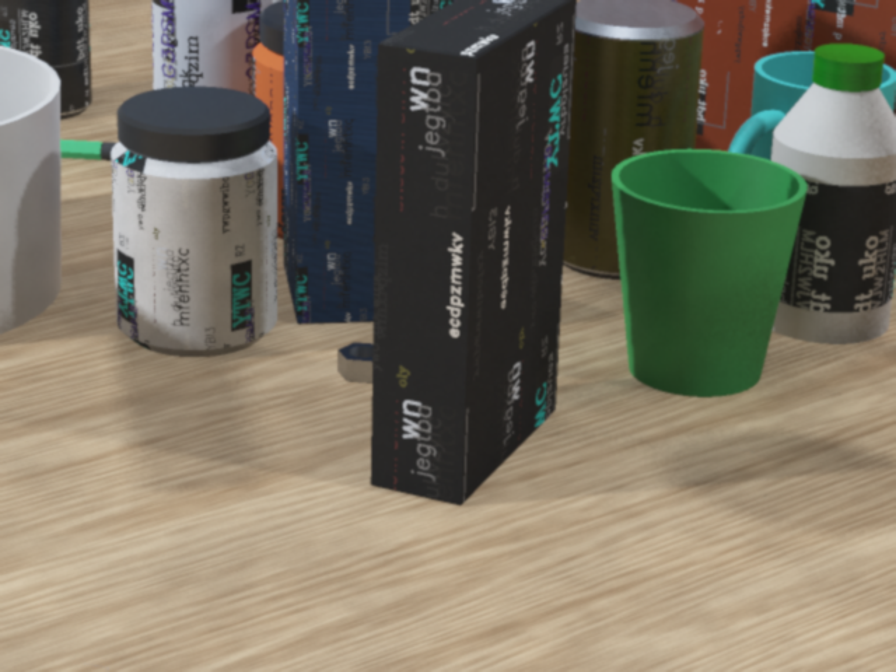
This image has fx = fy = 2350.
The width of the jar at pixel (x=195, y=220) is 2.7 inches.
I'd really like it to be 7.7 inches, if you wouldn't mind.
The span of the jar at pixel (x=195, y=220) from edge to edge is 2.7 inches.
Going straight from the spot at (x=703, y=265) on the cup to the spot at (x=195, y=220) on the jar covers 8.3 inches.
